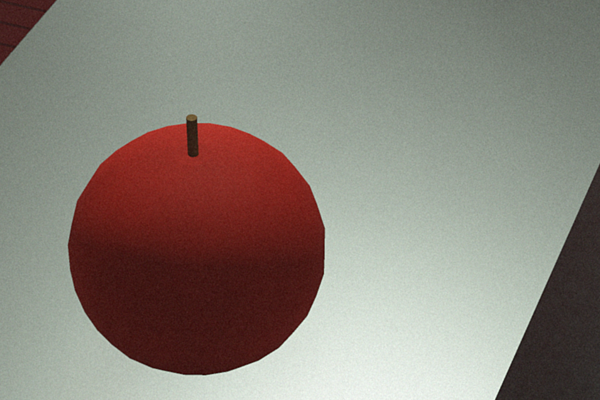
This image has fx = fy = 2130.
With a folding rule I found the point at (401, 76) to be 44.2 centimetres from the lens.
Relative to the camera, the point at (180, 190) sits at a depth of 34.7 centimetres.
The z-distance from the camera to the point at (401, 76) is 44.2 centimetres.
